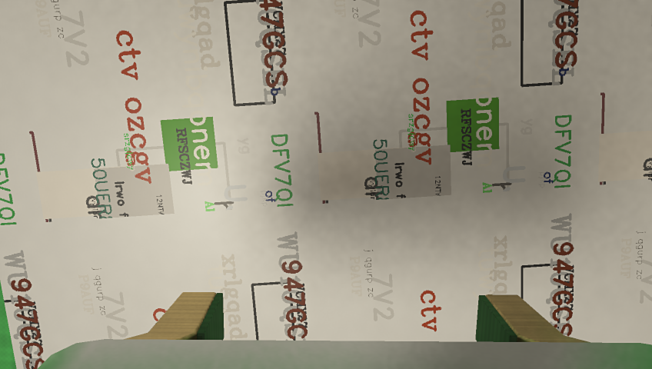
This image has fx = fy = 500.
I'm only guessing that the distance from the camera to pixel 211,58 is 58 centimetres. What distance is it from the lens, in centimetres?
20.9 centimetres
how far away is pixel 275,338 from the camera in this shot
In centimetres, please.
23.1 centimetres
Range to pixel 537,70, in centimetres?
21.1 centimetres
